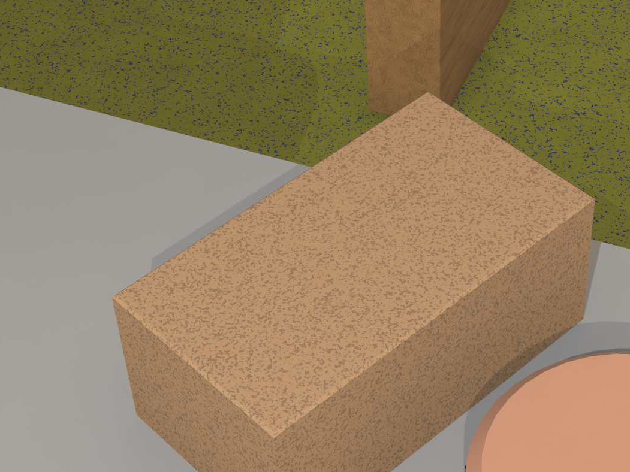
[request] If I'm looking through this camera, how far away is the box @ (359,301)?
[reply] 0.421 m
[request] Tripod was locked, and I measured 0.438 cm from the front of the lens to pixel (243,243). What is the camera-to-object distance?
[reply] Roughly 0.438 m. The 0.438 cm figure must have the wrong number or unit.
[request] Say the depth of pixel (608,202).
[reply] 1.734 m
